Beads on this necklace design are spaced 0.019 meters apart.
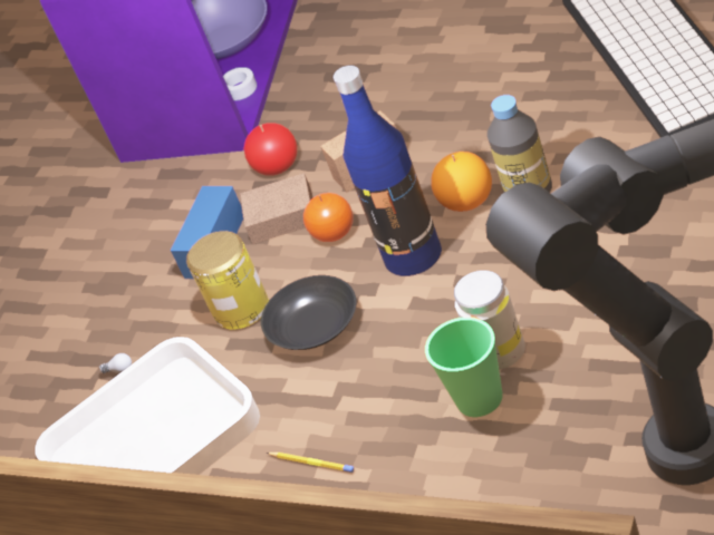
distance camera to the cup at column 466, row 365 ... 2.05 meters
